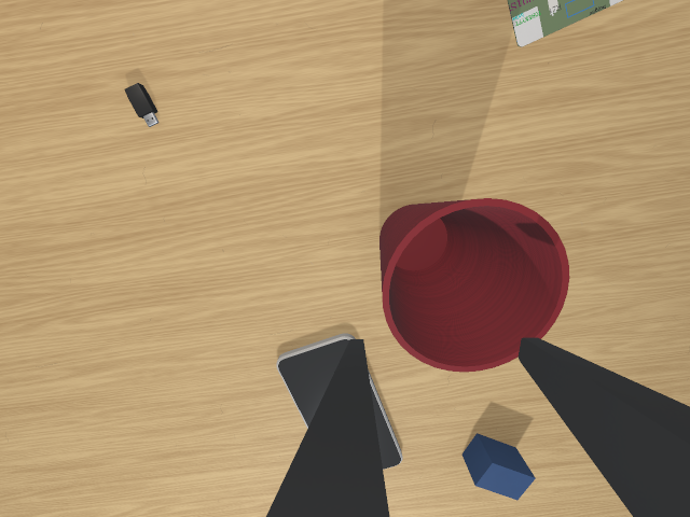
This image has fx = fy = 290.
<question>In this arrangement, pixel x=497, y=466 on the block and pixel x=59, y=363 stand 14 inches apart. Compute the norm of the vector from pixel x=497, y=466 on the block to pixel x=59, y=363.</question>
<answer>According to the information above, 14 inches.</answer>
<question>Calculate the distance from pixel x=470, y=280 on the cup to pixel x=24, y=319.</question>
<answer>12.7 inches</answer>
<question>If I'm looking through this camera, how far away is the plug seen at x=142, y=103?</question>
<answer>6.8 inches from the camera.</answer>
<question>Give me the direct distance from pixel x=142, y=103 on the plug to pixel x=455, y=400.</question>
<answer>Straight line: 12.1 inches.</answer>
